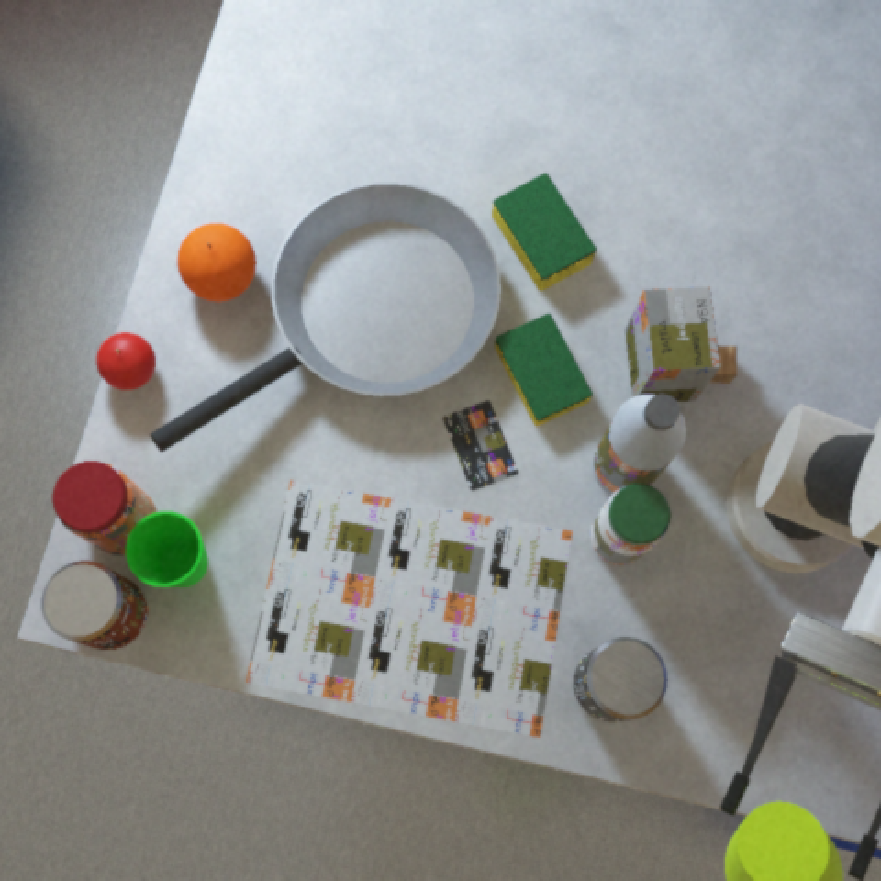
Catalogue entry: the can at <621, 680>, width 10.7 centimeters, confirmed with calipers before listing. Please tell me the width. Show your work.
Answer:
True size ~ 10.7 cm (given)
No estimate is needed, so the answer is 10.7 cm.
